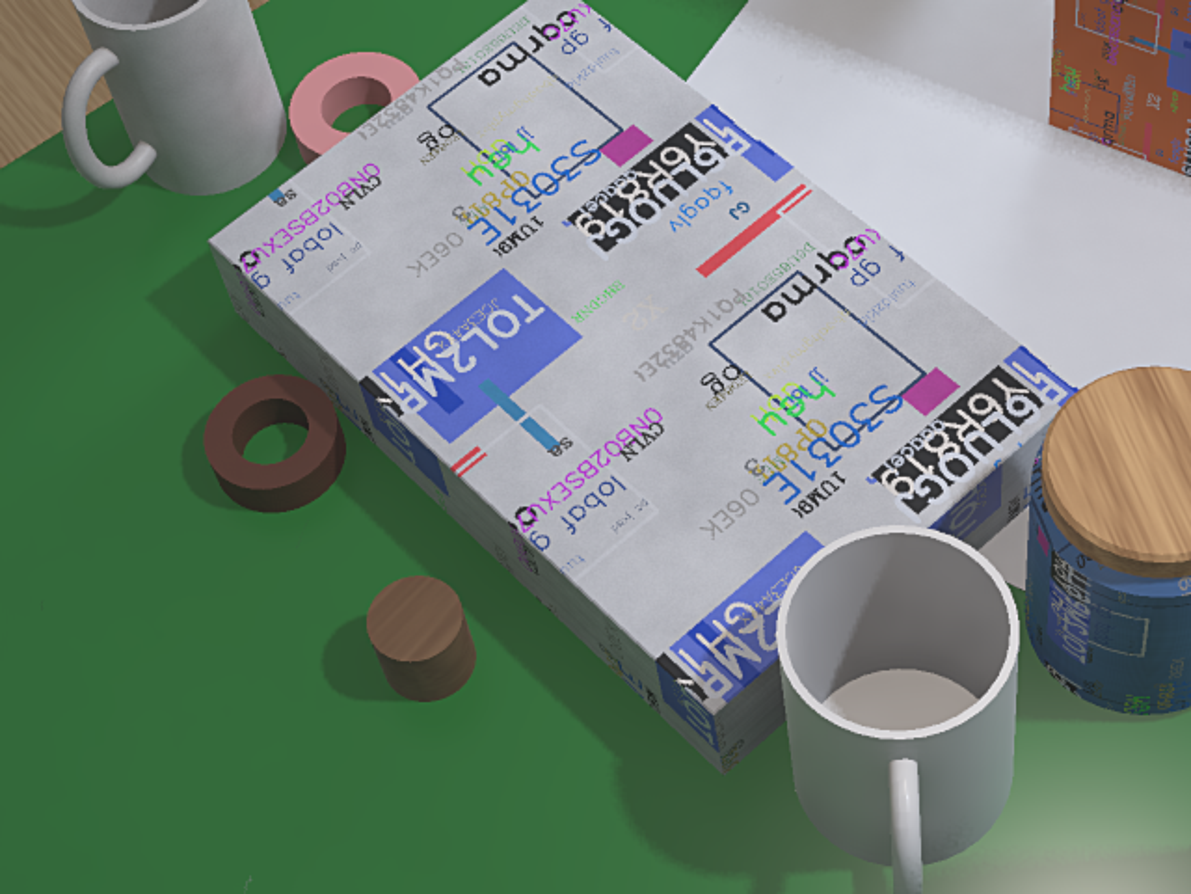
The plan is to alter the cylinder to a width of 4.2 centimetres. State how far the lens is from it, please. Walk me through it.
Actual size ≈ 3.5 cm
Edges: (377, 653), (465, 624)
Size in the image = sqrt((465 - 377)^2 + (653 - 624)^2) = 93 px
Focal length ≈ 2630 px
Depth = focal length * actual size / size in the image = 2630 * 3.5 / 93 = 99.0 cm
